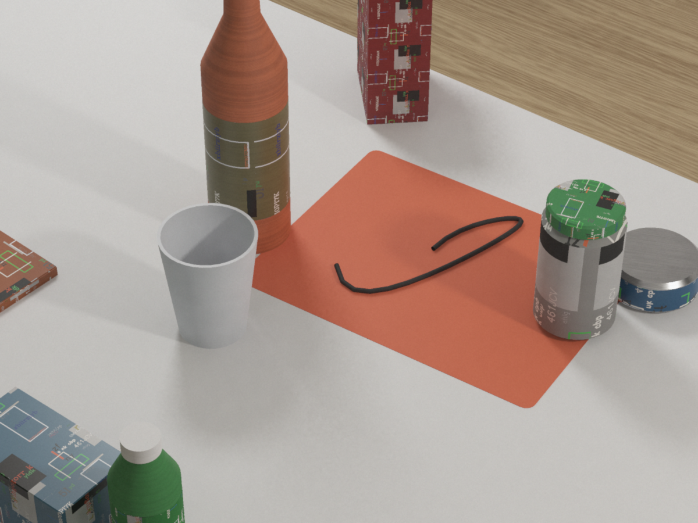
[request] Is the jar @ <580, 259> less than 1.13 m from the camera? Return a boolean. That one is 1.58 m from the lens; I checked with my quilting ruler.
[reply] false
